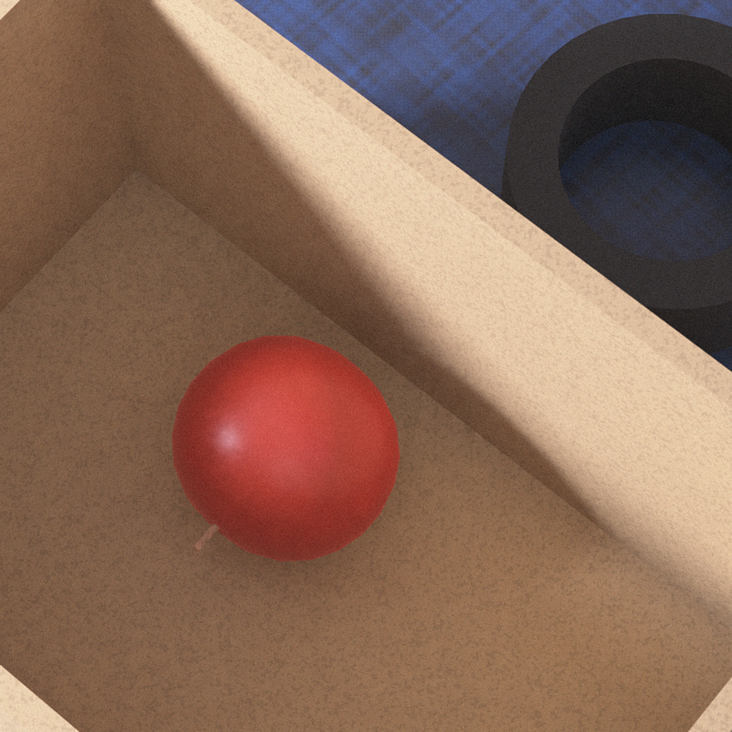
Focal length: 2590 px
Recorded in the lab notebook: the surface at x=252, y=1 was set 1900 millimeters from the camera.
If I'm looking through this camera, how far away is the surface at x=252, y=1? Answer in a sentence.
The depth is 1900 millimeters.
